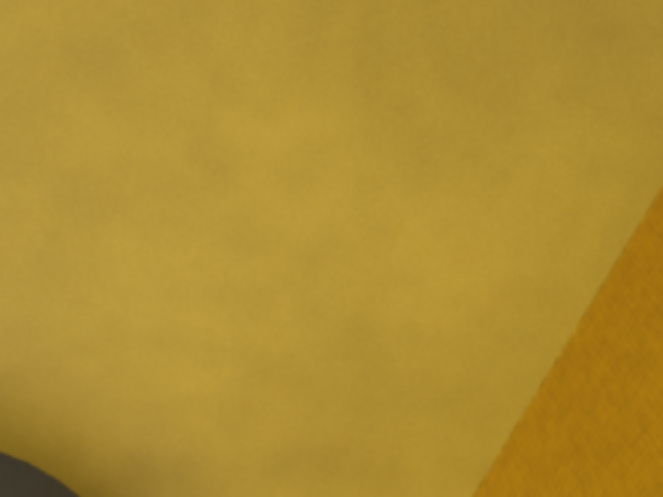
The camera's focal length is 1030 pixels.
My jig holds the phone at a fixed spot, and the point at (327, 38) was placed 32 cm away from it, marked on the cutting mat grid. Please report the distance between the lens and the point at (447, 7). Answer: 32.1 cm
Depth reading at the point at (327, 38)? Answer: 32 cm
